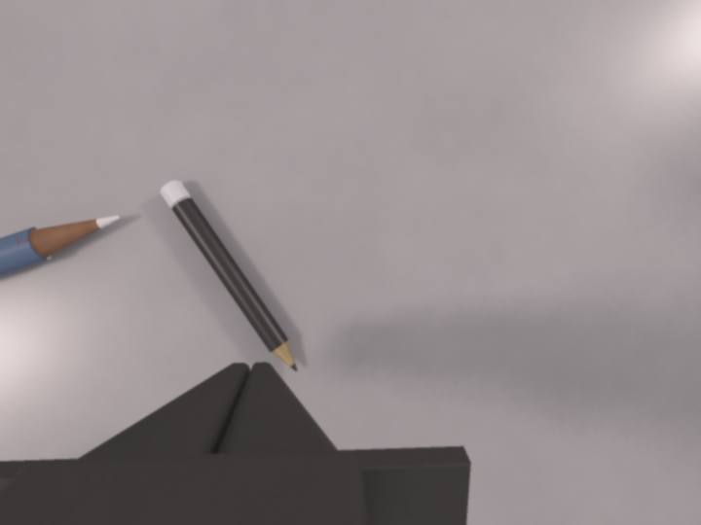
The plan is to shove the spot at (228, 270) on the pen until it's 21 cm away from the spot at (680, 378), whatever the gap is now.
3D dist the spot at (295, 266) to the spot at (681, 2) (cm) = 21.3
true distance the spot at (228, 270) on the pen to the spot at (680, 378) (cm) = 20.4
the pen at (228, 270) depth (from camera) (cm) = 17.7
